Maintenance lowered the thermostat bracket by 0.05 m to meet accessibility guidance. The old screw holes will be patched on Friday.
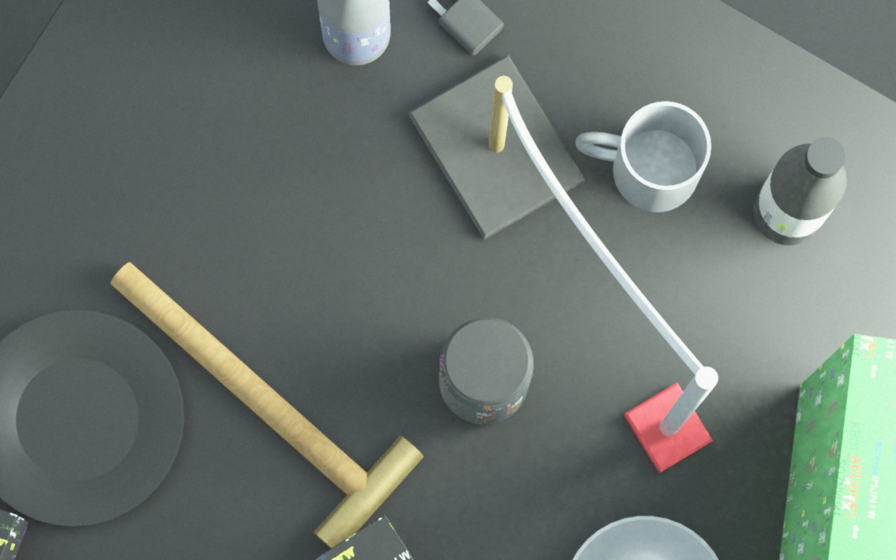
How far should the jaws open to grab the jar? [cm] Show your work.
Depth ≈ 223.0 cm
Opposite edges: (439, 371), (532, 371)
Span in the image = 532 - 439 = 93 px
Focal length ≈ 2740 px
True span = depth × span in the image / focal length = 223.0 × 93 / 2740 = 7.6 cm
